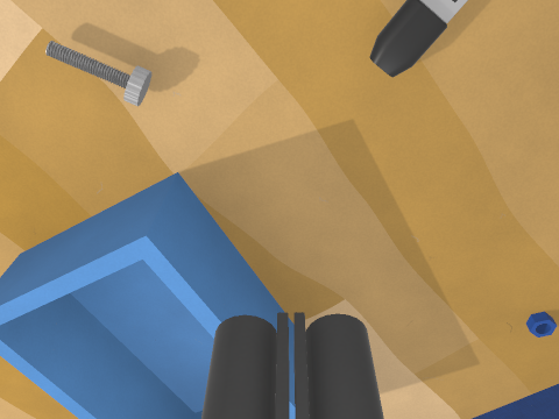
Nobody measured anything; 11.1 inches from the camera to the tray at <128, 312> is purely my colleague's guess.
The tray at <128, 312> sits 8.5 inches from the camera.
